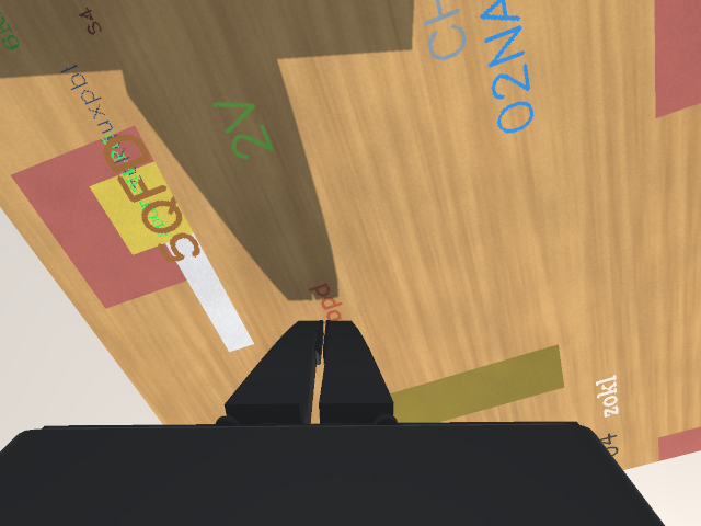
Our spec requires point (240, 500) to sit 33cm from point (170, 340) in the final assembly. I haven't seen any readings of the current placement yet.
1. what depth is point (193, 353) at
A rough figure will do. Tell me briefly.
The depth of point (193, 353) is 14cm.
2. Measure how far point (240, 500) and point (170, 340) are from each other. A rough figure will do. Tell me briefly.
Straight-line distance, point (240, 500) to point (170, 340): 10cm.
